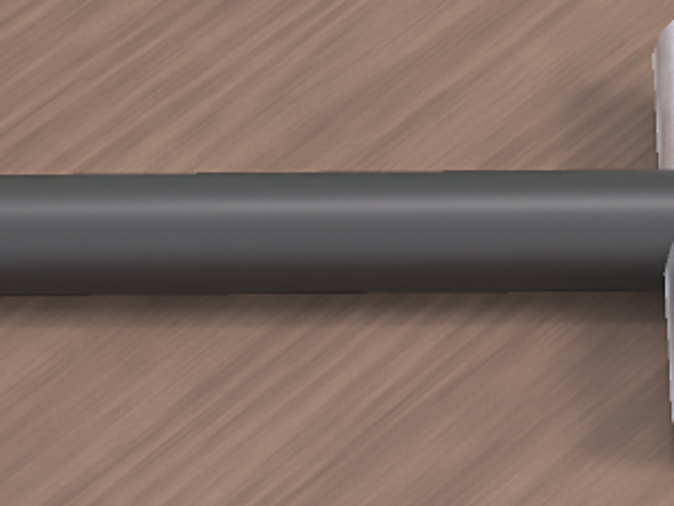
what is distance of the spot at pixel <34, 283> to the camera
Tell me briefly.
Somewhere near 99.2 cm.

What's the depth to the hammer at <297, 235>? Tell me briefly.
Looks like 98.6 cm.

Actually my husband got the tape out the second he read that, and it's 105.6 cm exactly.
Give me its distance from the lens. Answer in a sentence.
You said it's 105.6 cm.

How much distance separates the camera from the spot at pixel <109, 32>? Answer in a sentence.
It's 114.3 cm away.

